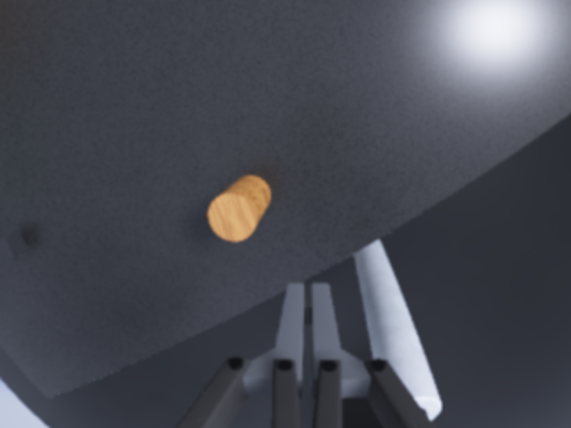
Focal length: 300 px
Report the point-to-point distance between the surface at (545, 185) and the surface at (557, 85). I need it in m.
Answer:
1.052 m.
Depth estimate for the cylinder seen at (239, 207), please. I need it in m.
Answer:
0.222 m.
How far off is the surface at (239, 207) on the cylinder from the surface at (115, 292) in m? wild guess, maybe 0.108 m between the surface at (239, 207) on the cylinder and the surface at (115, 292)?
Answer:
0.26 m.
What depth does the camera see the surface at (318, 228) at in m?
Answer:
0.289 m.
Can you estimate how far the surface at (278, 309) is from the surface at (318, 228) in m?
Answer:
1.021 m.
